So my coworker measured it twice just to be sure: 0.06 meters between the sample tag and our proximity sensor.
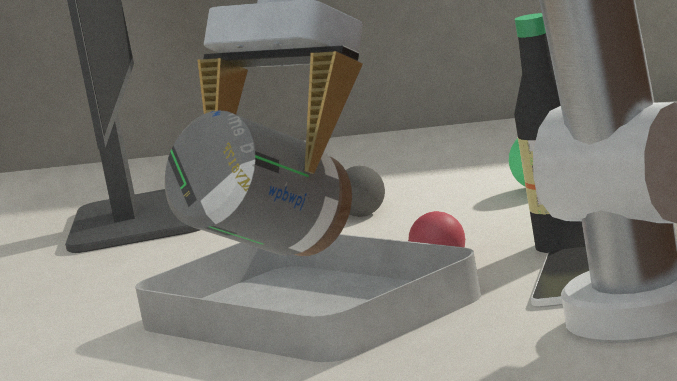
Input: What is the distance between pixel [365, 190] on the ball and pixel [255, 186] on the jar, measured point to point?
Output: The vector from pixel [365, 190] on the ball to pixel [255, 186] on the jar has a length of 0.94 meters.
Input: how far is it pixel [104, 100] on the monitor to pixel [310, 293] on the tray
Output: The vector from pixel [104, 100] on the monitor to pixel [310, 293] on the tray has a length of 0.38 meters.
